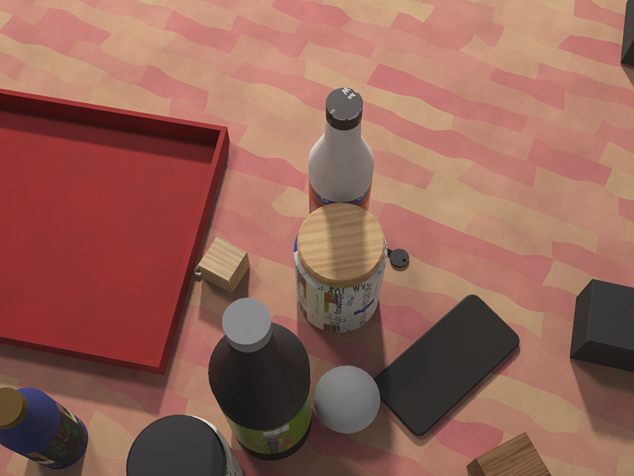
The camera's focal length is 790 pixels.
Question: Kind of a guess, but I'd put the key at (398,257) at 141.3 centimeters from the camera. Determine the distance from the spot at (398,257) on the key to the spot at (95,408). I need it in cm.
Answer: 33.8 centimeters.

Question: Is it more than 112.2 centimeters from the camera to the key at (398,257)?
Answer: No.

